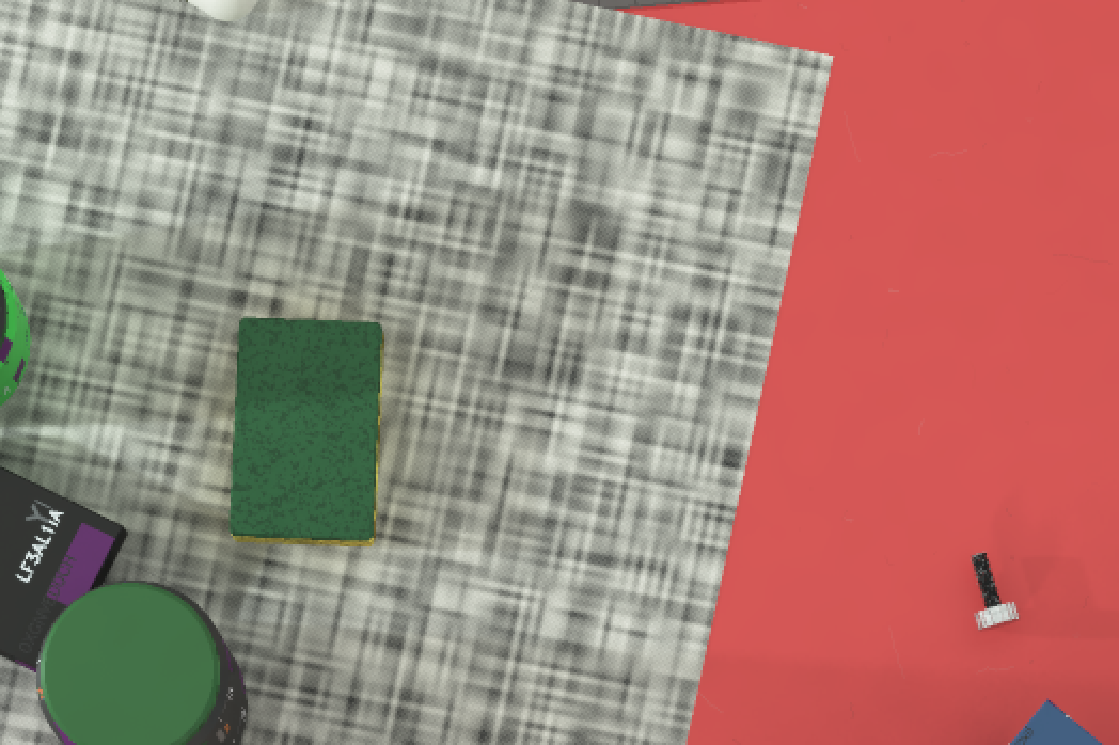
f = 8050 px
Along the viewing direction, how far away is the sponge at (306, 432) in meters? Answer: Maybe 3.51 m.
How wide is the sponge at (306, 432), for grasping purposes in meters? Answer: Around 0.06 m, I'd say.
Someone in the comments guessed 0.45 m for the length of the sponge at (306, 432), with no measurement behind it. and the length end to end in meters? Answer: around 0.1 m
